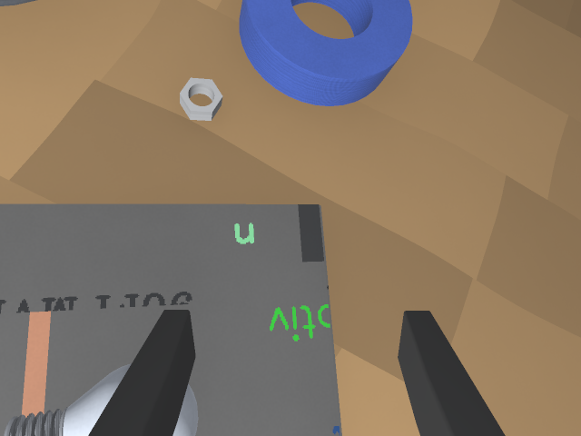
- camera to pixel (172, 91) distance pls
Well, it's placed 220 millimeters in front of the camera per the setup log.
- 220 millimeters
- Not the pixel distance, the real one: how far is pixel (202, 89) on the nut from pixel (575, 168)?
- 220 millimeters
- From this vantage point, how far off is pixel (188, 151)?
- 213 millimeters
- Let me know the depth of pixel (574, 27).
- 299 millimeters
